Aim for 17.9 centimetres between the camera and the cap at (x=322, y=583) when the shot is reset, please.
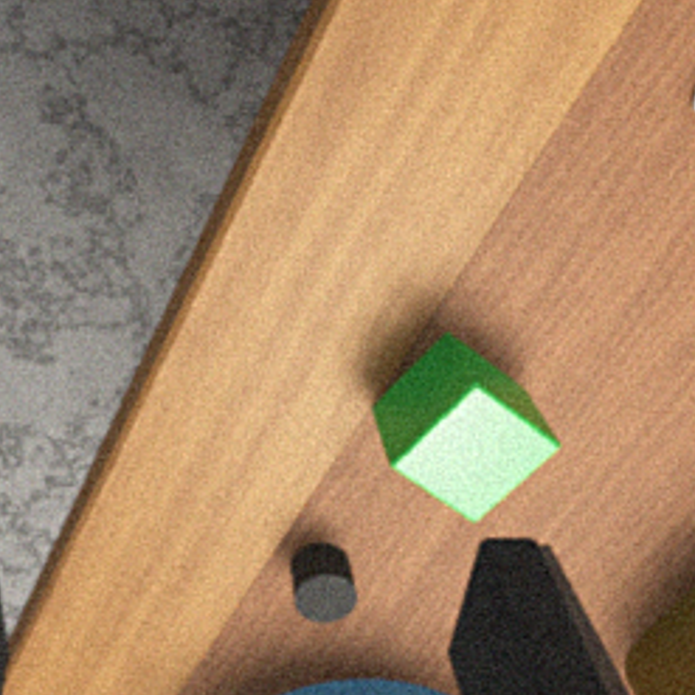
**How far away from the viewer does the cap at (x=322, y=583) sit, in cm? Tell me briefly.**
The cap at (x=322, y=583) sits 26.7 centimetres from the camera.

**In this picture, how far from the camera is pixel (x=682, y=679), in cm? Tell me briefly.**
The depth of pixel (x=682, y=679) is 29.3 centimetres.

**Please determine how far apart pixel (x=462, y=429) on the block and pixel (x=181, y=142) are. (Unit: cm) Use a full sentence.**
As the crow flies, pixel (x=462, y=429) on the block to pixel (x=181, y=142) is 70.6 centimetres.

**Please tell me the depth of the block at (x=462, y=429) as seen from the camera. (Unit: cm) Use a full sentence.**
The z-distance from the camera to the block at (x=462, y=429) is 23.1 centimetres.

